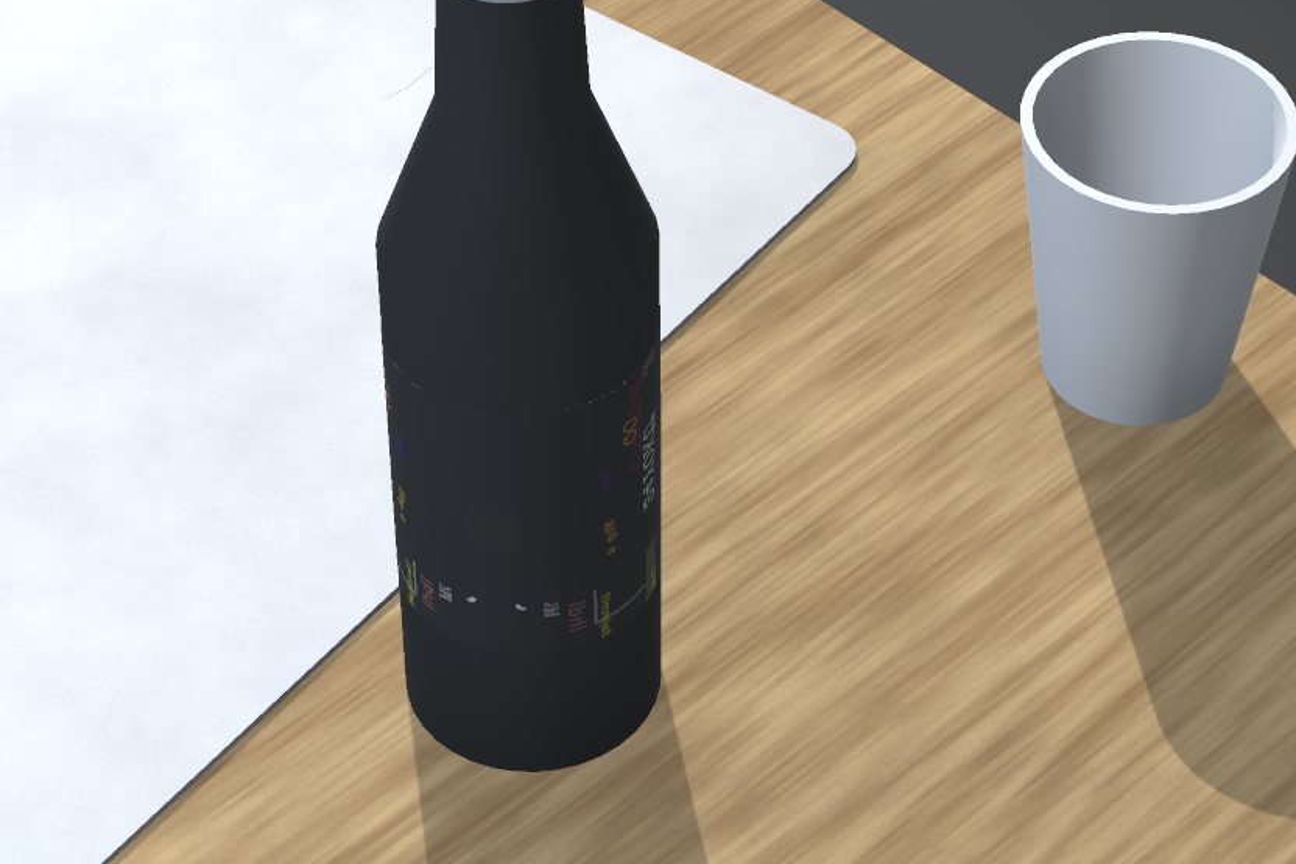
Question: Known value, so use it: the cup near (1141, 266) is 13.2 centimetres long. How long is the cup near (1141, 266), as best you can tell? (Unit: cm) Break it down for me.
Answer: True size = 13.2 cm (given)
There's nothing to calculate: the length is 13.2 cm.
